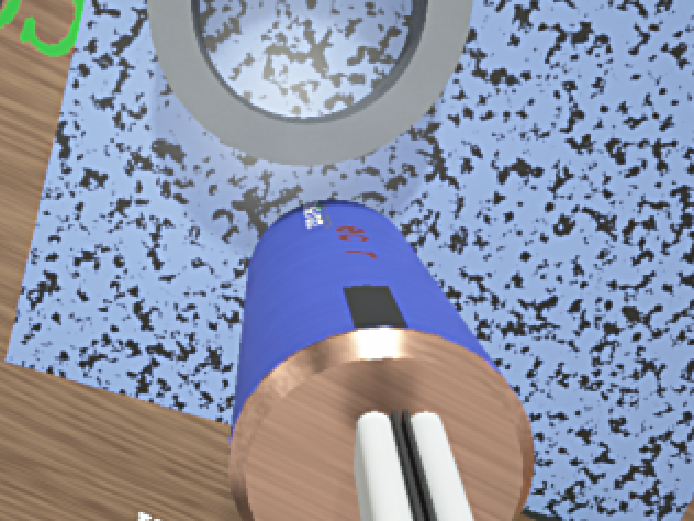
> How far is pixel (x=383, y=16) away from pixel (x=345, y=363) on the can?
approx 14.4 cm
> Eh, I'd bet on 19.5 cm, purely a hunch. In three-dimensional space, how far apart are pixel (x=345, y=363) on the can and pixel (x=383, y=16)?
Approximately 14.4 cm.
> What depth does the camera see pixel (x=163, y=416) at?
Around 26.4 cm.
